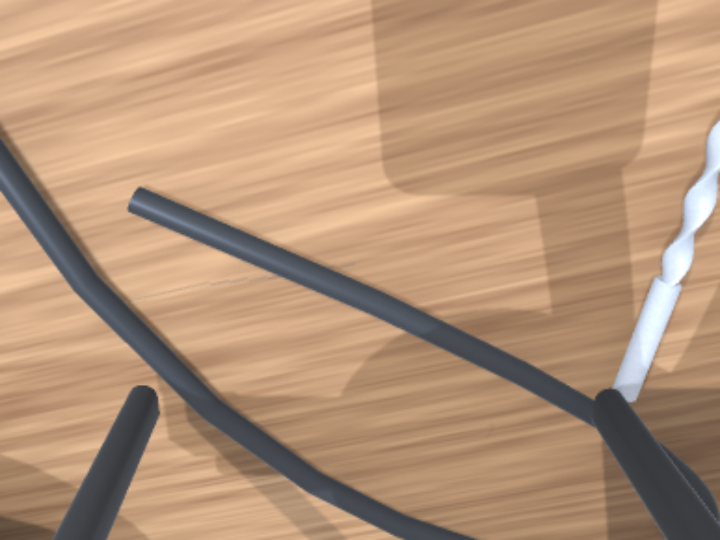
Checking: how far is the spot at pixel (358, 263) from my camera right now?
10.7 cm.

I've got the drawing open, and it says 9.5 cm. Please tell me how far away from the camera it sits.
9.5 cm.

